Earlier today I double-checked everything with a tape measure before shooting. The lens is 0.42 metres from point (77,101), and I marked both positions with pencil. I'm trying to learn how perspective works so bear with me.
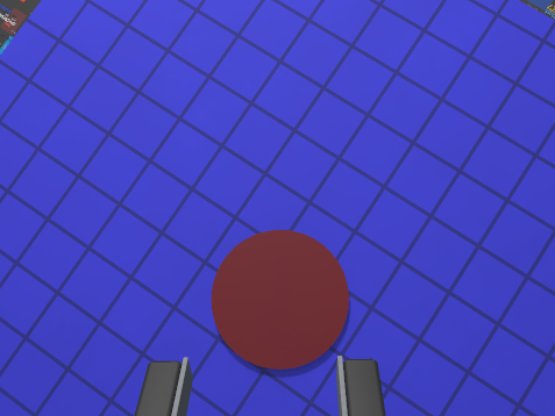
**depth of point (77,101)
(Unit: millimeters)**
420 mm

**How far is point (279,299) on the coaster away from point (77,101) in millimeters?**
229 mm

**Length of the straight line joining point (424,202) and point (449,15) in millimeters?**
153 mm

